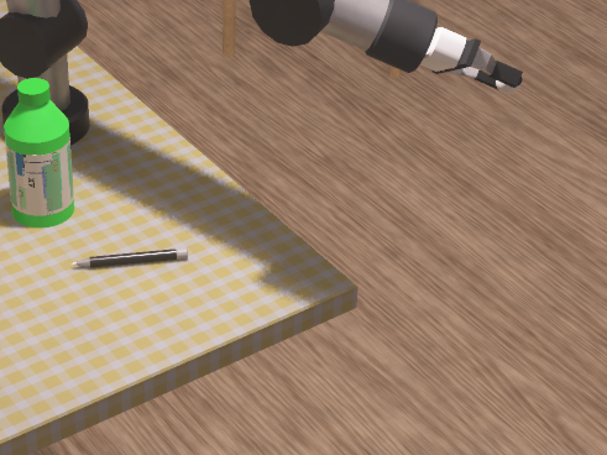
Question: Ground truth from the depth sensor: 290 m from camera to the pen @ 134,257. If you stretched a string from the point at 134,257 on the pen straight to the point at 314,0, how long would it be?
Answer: 0.34 m.

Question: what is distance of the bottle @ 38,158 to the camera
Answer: 1.54 m.

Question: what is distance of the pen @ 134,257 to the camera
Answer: Roughly 1.54 m. The 290 m figure must have the wrong number or unit.

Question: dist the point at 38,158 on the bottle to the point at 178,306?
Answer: 0.2 m.

